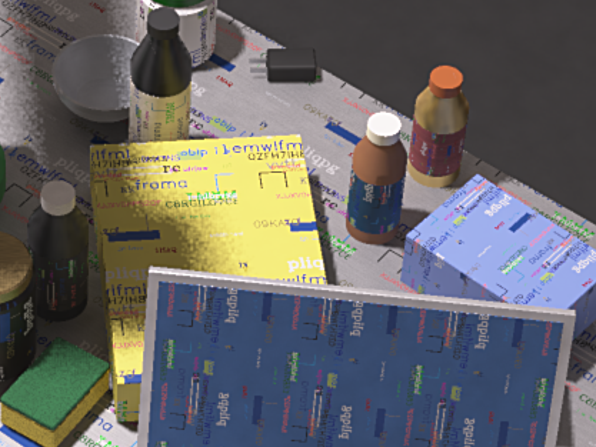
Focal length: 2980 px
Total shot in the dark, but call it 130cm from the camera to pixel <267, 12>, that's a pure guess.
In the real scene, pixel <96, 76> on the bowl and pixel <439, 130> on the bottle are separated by 35cm, point to point.
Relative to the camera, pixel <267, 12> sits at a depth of 396cm.
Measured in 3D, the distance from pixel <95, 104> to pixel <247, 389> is 47cm.
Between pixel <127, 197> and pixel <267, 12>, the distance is 125cm.
